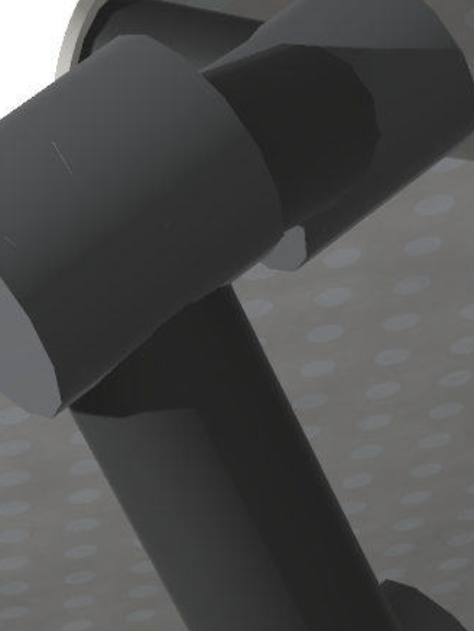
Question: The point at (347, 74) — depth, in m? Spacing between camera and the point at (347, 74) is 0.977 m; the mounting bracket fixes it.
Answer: That's 0.977 m.

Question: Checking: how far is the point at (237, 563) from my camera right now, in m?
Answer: It's 0.84 m away.

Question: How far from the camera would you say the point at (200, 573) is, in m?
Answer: The camera is 0.845 m from the point at (200, 573).

